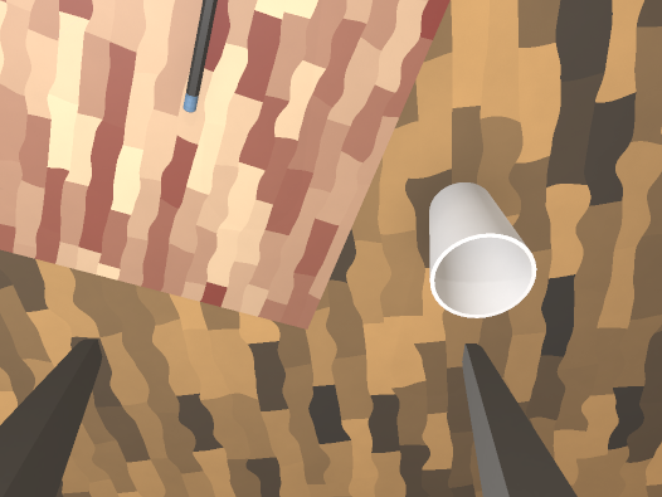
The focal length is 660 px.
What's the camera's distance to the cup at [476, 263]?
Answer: 507 millimetres
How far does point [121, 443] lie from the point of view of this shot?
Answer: 678 millimetres
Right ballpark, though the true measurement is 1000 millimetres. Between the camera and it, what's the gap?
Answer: 1000 millimetres
